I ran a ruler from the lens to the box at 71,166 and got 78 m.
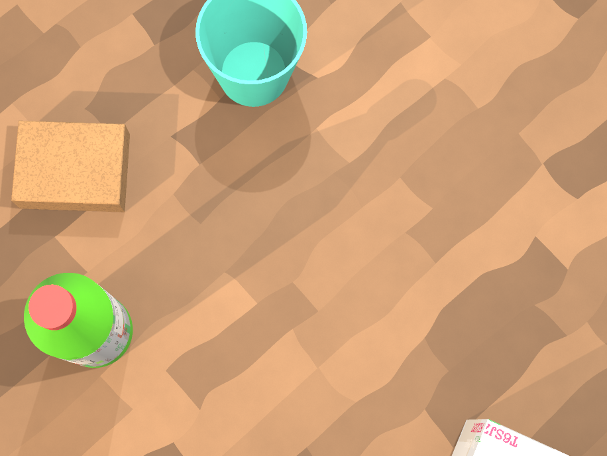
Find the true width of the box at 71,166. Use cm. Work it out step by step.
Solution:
78 m can't be right, so I'll go by the picture.
Depth ≈ 77.9 cm
Endpoints: (14, 164), (127, 168)
Span in pixels = √((127 − 14)² + (168 − 164)²) = 113 px
Focal length ≈ 910 px
Actual span = depth × span in pixels ÷ focal length = 77.9 × 113 ÷ 910 = 9.7 cm
